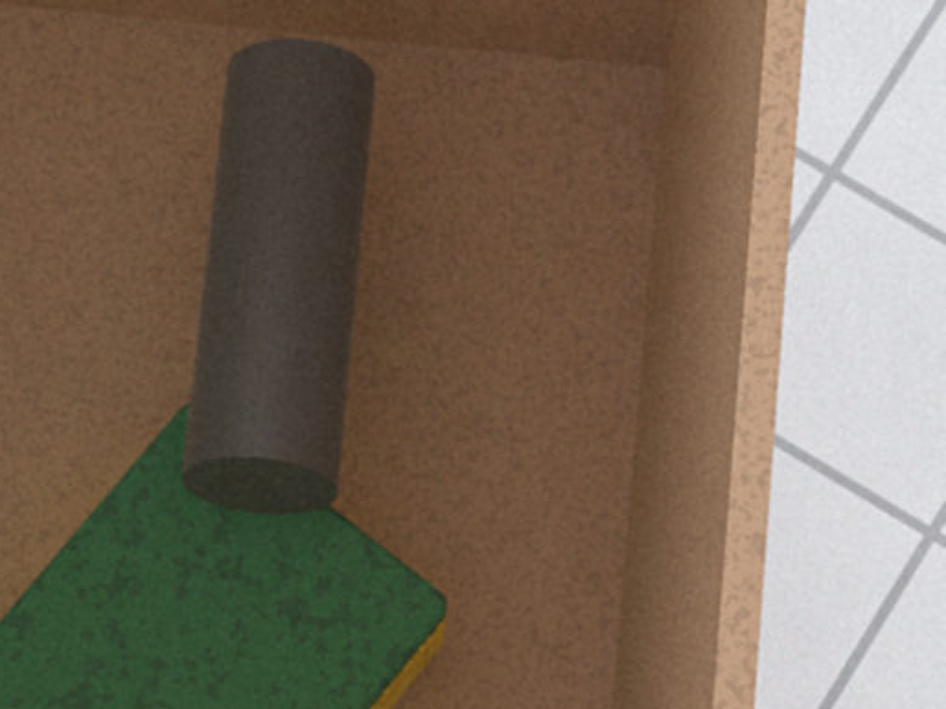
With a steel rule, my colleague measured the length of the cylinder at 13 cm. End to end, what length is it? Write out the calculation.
True size = 13.0 cm (from the question)
No estimate is needed, so the answer is 13.0 cm.
